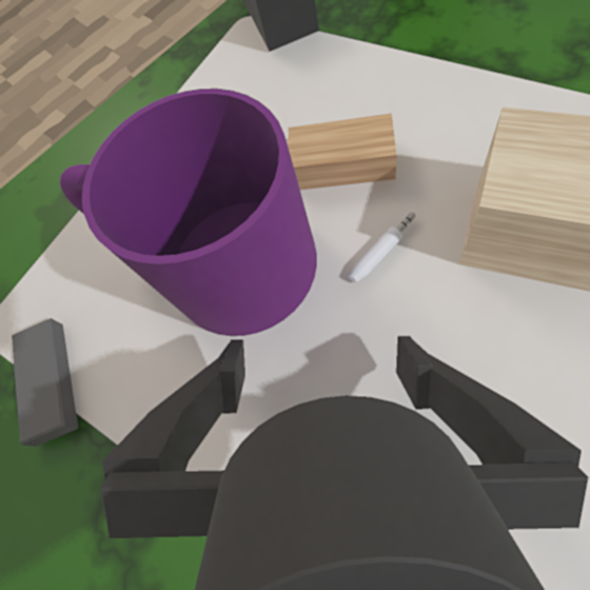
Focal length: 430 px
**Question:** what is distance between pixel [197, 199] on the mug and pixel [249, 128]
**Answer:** 59 mm

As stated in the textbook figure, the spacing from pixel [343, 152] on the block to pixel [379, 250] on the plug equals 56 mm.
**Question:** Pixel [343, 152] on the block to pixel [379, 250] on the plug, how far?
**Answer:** 56 mm

